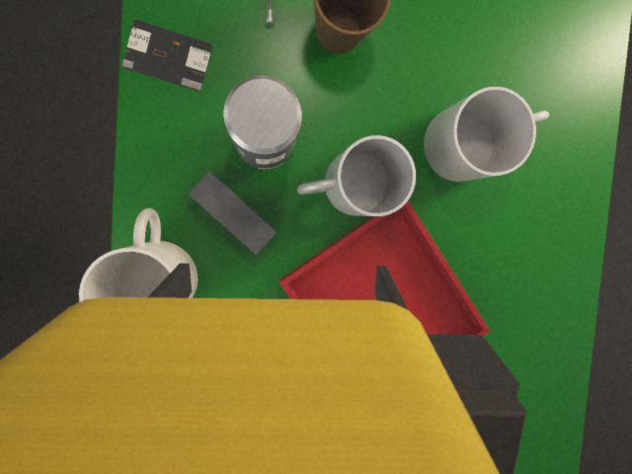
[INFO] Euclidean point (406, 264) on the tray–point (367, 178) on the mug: 0.115 meters
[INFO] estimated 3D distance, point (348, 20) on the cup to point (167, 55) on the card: 0.208 meters
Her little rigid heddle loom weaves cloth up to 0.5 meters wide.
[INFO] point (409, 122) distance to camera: 0.465 meters
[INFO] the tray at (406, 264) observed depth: 0.472 meters
